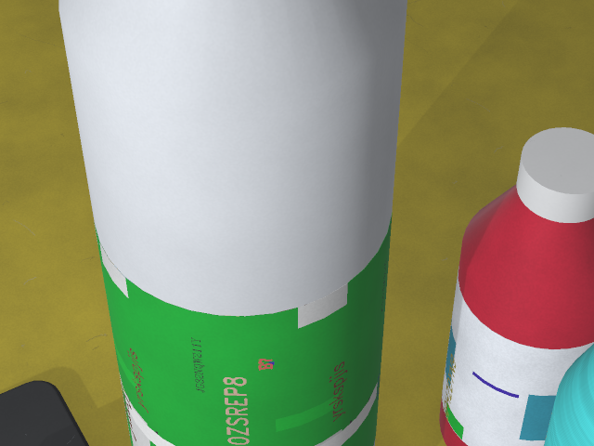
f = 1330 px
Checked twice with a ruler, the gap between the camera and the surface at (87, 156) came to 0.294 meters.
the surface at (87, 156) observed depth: 0.294 meters.
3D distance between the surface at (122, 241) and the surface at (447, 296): 0.197 meters.
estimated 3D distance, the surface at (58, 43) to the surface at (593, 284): 0.294 meters.
